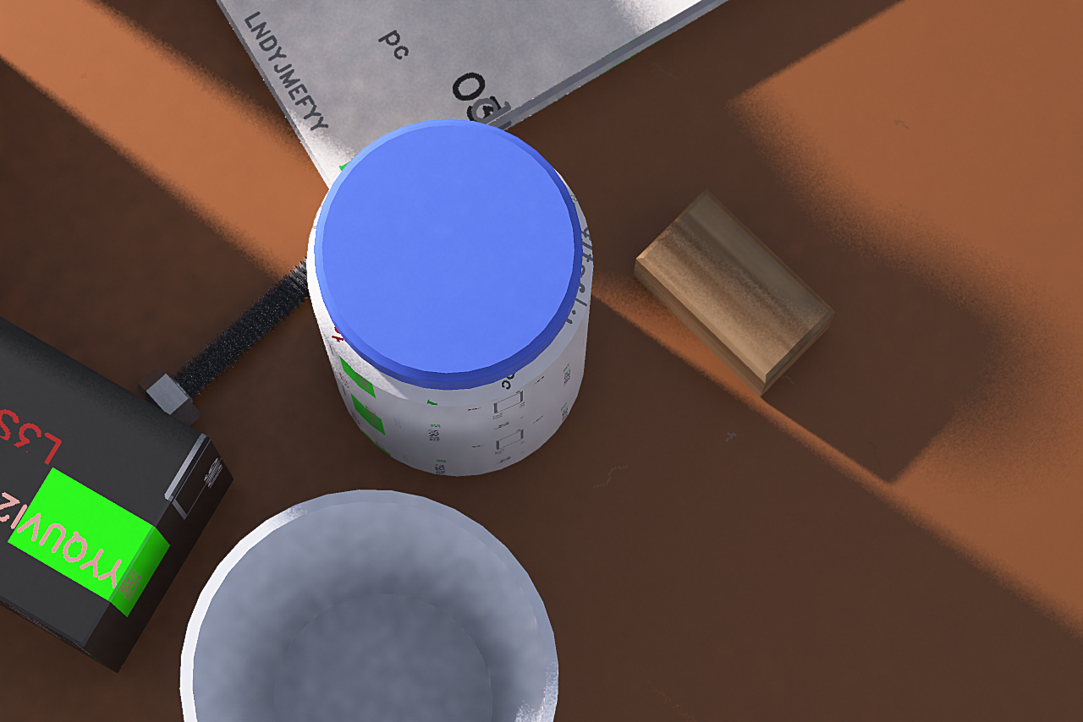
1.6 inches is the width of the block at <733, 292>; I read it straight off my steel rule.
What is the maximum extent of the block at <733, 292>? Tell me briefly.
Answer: 2.5 inches end to end.
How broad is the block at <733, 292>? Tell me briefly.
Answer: You said it's 1.6 inches.
